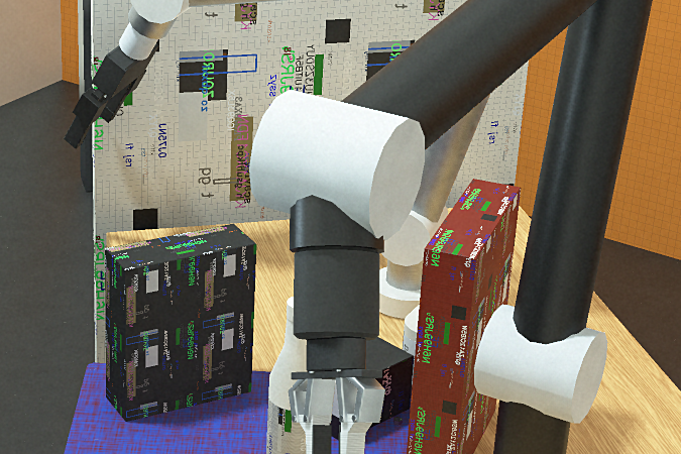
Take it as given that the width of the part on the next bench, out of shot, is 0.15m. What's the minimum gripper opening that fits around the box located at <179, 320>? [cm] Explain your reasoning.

Distance ~ 198.0 cm
Endpoints: (106, 323), (253, 321)
Size in the image = sqrt((253 - 106)**2 + (323 - 321)**2) = 147 px
Focal length ~ 1680 px
Real size = distance * size in the image / focal length = 198.0 * 147 / 1680 = 17.3 cm
